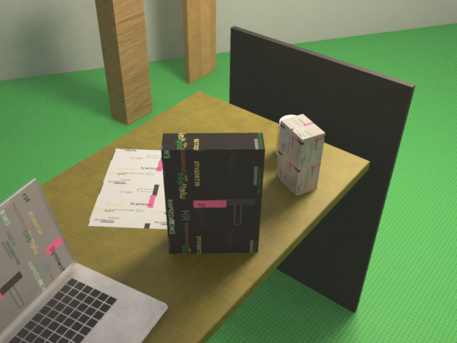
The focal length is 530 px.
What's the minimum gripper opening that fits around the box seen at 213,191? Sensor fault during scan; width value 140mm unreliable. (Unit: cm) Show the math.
Distance from the camera ≈ 103.1 cm
Opposite edges: (164, 193), (261, 192)
Apparent span = √((261 − 164)² + (193 − 192)²) = 97 px
Actual span = distance from the camera × apparent span ÷ focal length = 103.1 × 97 ÷ 530 = 18.9 cm
